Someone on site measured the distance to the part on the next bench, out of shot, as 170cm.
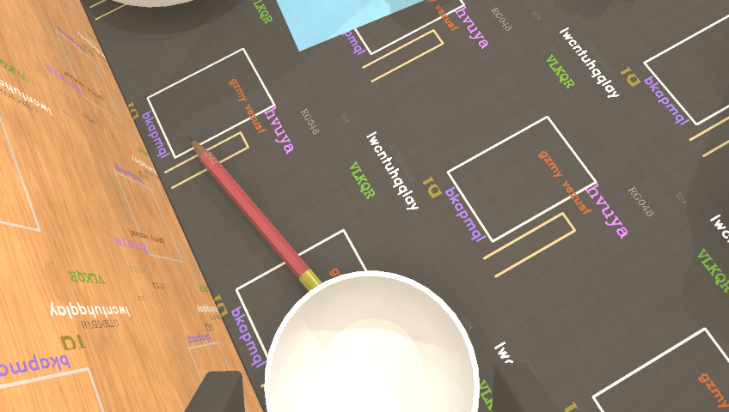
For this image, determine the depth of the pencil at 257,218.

28.6cm

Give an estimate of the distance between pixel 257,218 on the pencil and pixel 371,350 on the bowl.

11.7cm

